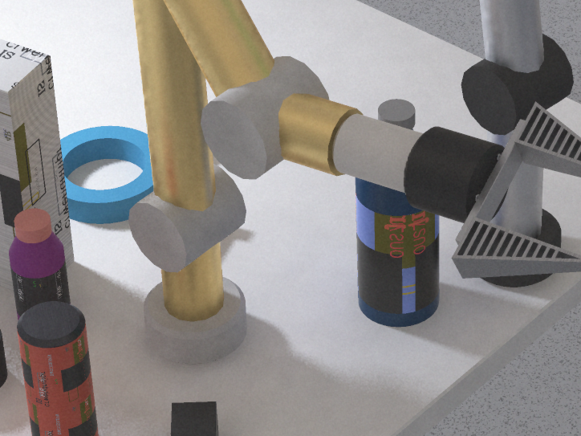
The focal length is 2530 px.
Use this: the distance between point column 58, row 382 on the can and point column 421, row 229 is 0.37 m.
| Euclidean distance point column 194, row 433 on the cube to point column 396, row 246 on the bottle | 0.26 m. |
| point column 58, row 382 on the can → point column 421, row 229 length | 0.37 m. |
